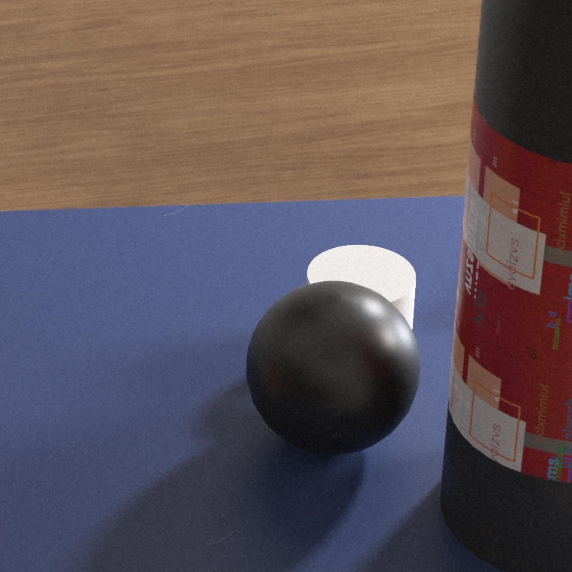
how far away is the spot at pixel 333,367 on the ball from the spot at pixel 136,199 2816 mm
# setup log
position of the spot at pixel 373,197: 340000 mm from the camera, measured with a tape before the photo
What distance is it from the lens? That 340000 mm doesn't fit this picture. I'd estimate 3614 mm.
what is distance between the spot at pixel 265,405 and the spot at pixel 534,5 184 mm
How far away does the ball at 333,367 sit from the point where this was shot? 787 mm
